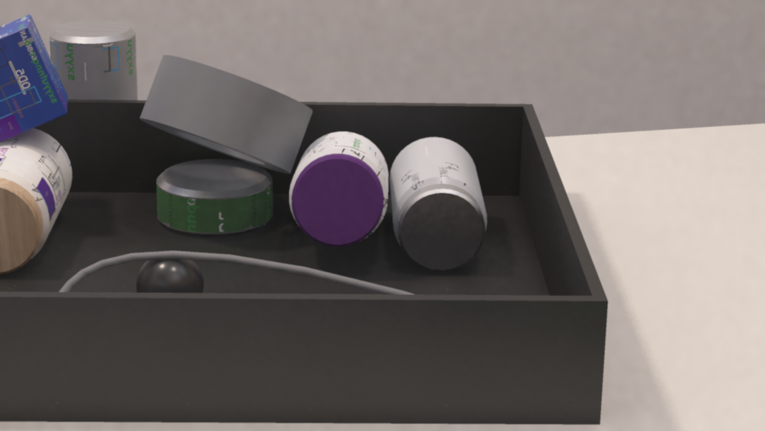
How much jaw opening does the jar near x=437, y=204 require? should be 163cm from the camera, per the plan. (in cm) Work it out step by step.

Distance from the camera ~ 116.9 cm
Opposite edges: (392, 214), (481, 194)
Apparent size = sqrt((481 - 392)**2 + (214 - 194)**2) = 91 px
Focal length ~ 1710 px
Actual size = distance from the camera * apparent size / focal length = 116.9 * 91 / 1710 = 6.2 cm
